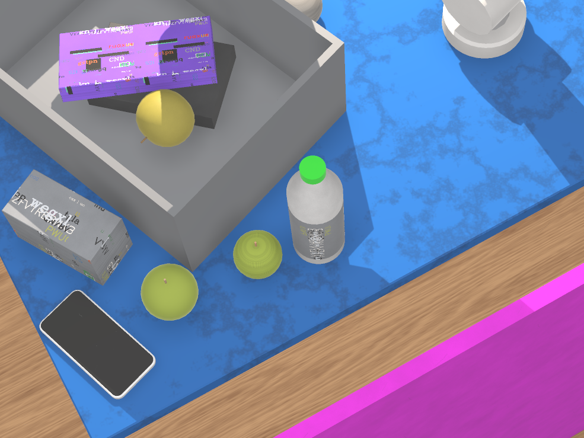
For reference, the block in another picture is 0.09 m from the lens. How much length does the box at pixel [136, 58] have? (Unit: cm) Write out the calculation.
Depth ~ 160.9 cm
Edges: (58, 68), (213, 49)
Span in the image = sqrt((213 - 58)**2 + (68 - 49)**2) = 156 px
Focal length ~ 1270 px
Real span = depth * span in the image / focal length = 160.9 * 156 / 1270 = 19.8 cm
